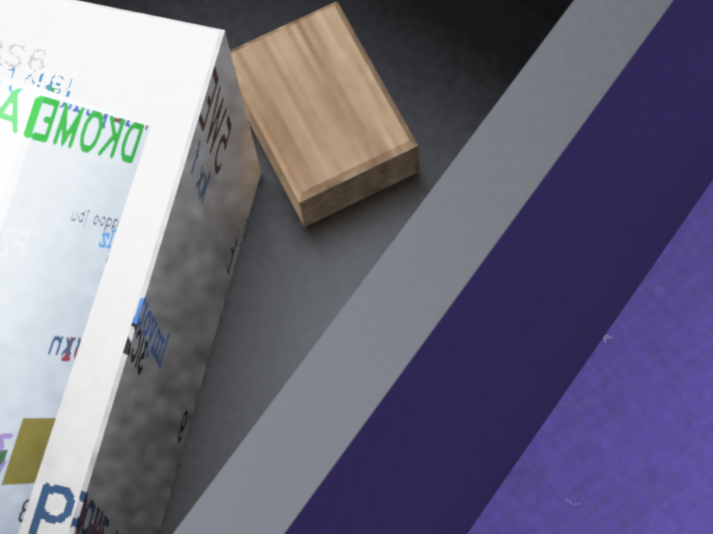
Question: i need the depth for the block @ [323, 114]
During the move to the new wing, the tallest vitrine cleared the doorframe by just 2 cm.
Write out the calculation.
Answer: Actual size: about 3.1 cm
Endpoints: (261, 144), (381, 80)
Size in the image = sqrt((381 - 261)^2 + (144 - 80)^2) = 136 px
Focal length: about 1880 px
Depth = focal length * actual size / size in the image = 1880 * 3.1 / 136 = 42.9 cm
